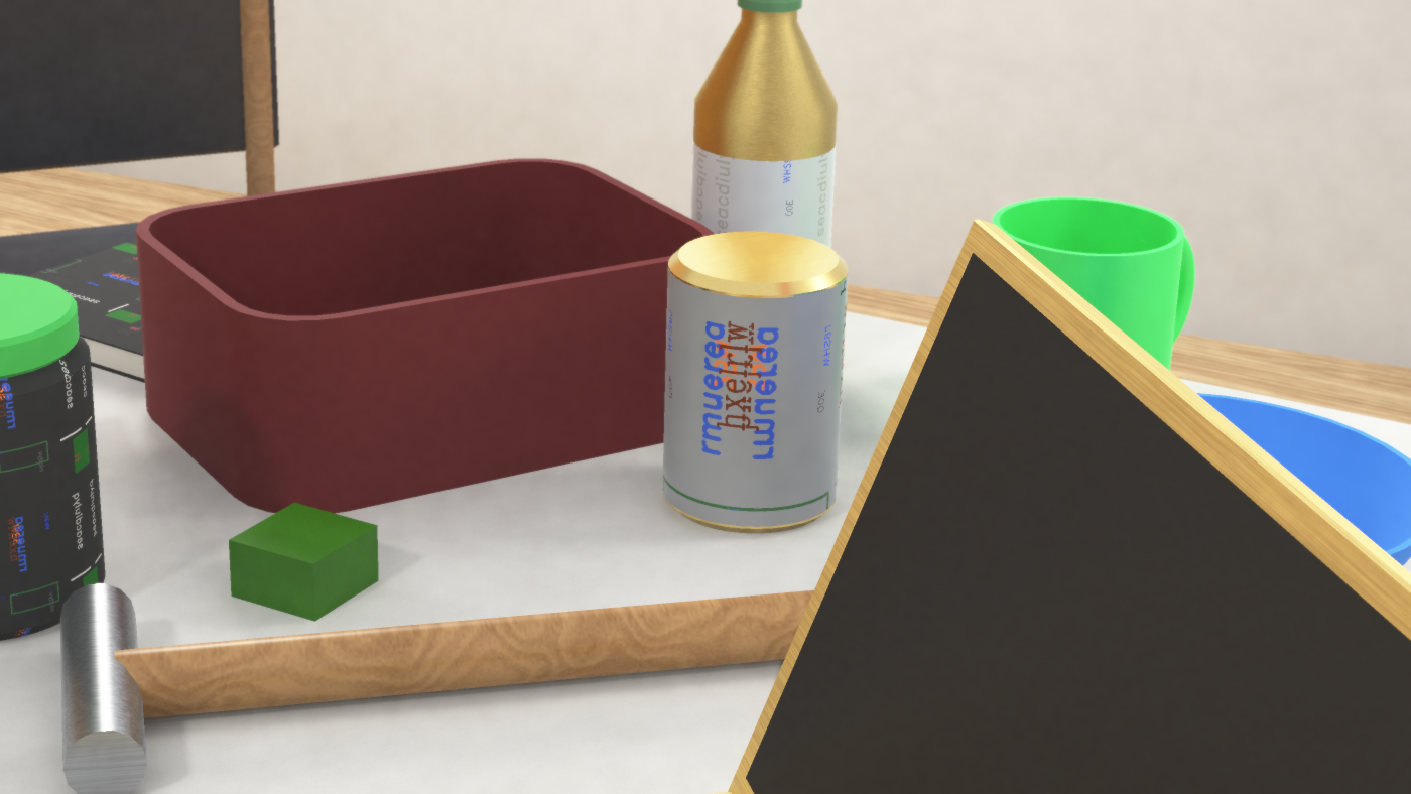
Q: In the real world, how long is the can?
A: Around 126 mm long.
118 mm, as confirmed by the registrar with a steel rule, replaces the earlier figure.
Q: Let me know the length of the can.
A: From what you told me, 118 mm.
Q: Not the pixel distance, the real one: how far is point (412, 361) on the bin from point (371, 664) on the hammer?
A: 178 mm
